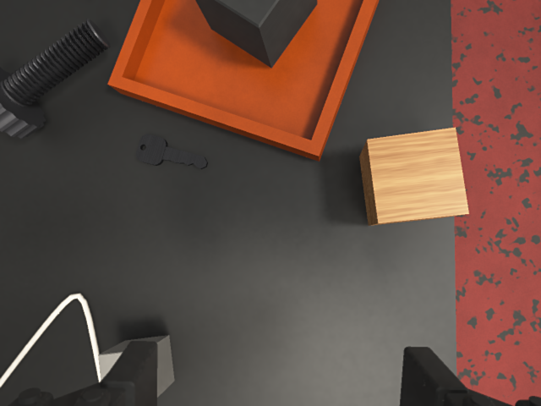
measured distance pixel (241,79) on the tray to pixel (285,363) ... 177 millimetres
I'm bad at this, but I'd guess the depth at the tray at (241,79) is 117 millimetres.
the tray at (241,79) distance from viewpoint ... 245 millimetres
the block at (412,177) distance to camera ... 187 millimetres
